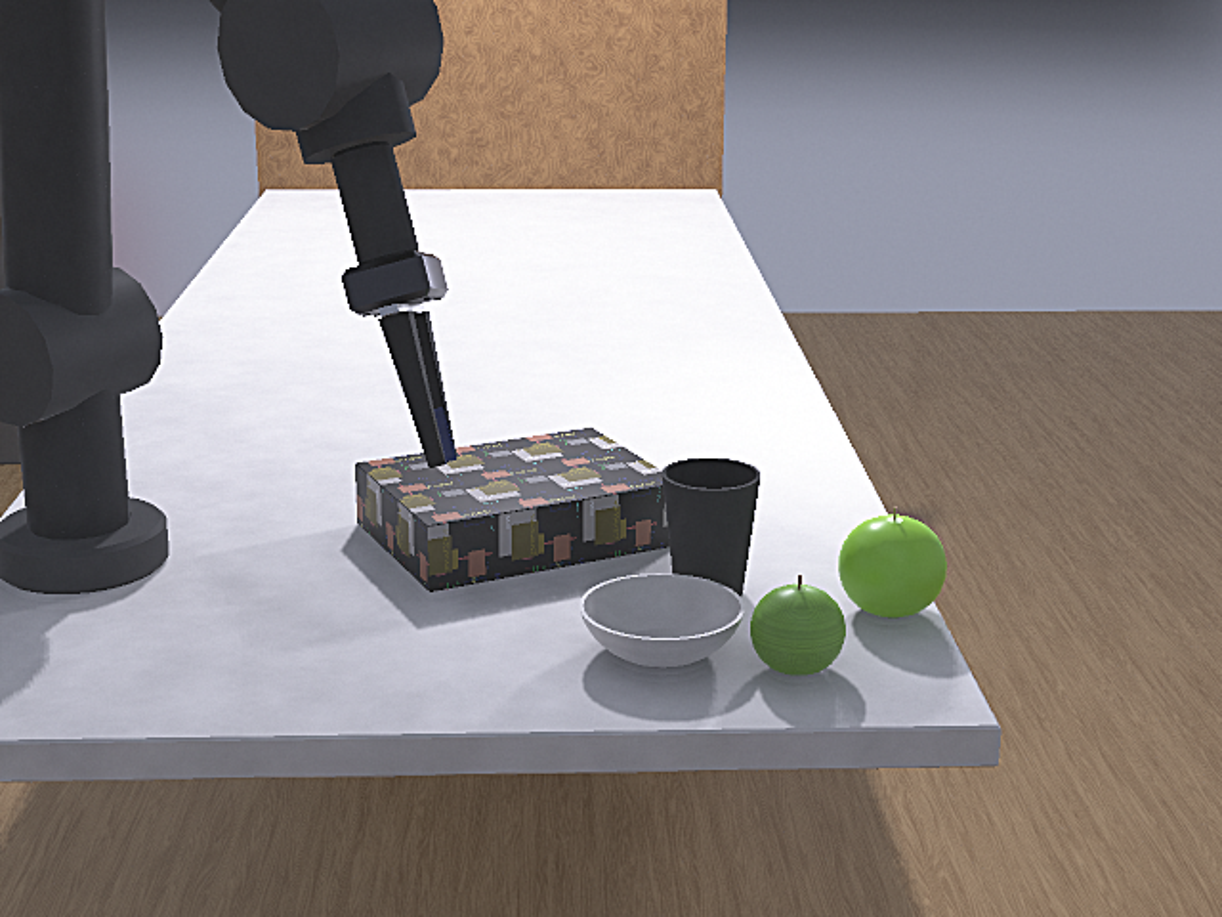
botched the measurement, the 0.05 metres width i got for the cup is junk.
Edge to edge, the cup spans 0.06 metres.
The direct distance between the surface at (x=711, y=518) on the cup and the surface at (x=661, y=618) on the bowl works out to 0.08 metres.
